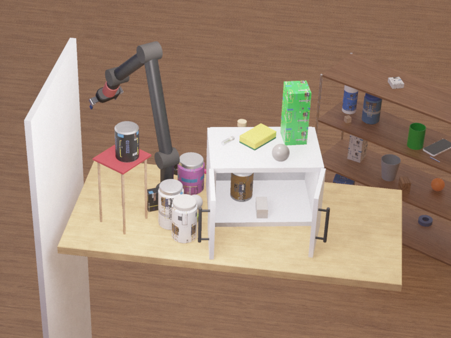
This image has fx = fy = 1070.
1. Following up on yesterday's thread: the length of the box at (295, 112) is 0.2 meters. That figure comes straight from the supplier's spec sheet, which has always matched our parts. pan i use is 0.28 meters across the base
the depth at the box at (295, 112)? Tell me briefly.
The depth at the box at (295, 112) is 3.2 meters.
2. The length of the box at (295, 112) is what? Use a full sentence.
The span of the box at (295, 112) along its longest direction is 0.2 meters.
